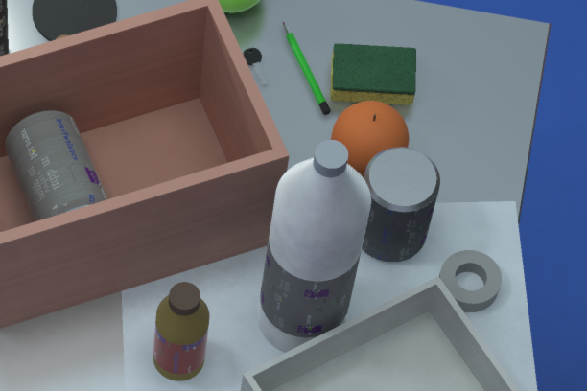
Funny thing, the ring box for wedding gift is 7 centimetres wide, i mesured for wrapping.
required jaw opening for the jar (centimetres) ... 8
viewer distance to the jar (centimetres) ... 252
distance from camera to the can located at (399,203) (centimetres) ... 247
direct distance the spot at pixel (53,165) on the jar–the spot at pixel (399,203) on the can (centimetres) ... 34
